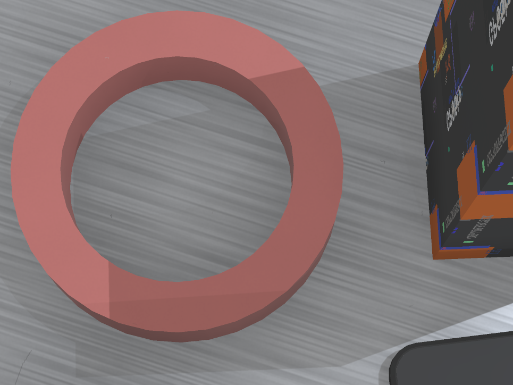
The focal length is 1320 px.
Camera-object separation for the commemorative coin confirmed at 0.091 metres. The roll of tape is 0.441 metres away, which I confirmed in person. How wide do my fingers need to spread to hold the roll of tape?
Roughly 0.108 metres
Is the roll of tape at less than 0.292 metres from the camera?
No
